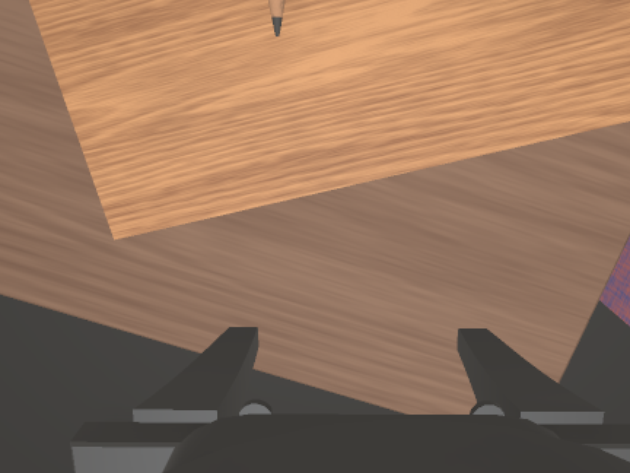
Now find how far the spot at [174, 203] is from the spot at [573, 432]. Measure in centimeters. 25
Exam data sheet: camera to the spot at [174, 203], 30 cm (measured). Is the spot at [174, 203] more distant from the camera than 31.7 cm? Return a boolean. False
